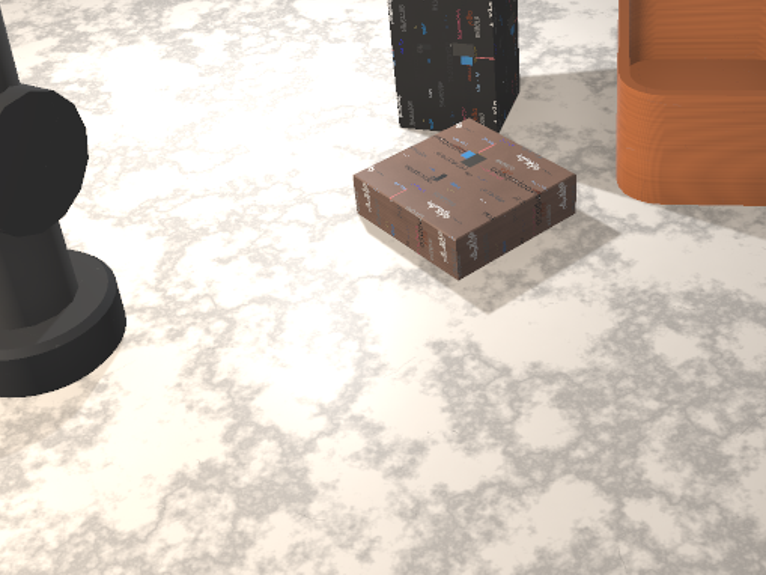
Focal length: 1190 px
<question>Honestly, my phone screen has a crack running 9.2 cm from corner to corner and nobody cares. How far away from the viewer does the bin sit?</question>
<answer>It's roughly 92.2 cm from the lens.</answer>
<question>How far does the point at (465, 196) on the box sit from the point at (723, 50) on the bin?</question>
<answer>approx 29.5 cm</answer>
